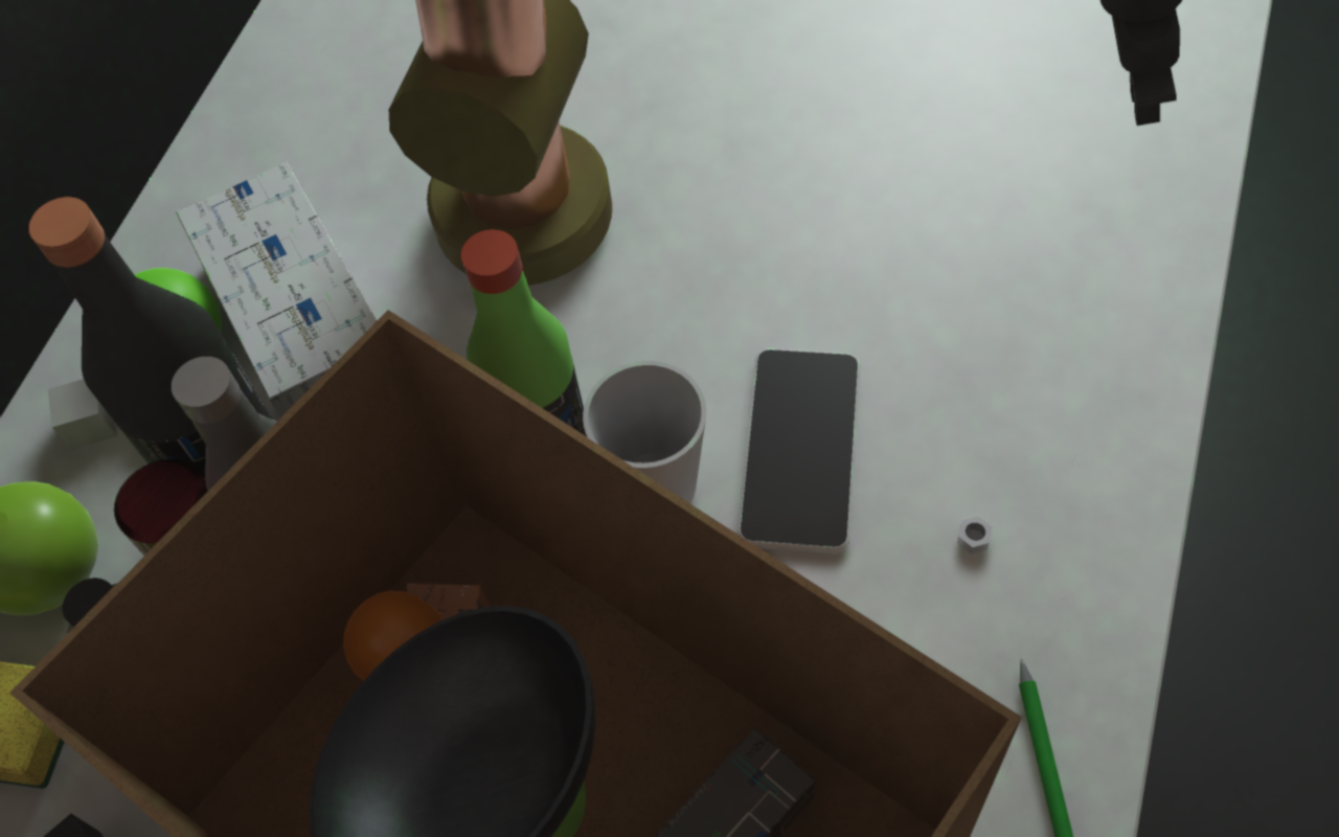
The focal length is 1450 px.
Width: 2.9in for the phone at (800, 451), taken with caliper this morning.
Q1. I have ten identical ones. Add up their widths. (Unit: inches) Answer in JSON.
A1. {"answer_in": 29}

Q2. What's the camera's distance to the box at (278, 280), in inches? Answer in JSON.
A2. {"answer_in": 39.6}

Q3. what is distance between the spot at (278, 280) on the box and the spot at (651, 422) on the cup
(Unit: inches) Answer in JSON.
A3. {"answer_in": 11.1}

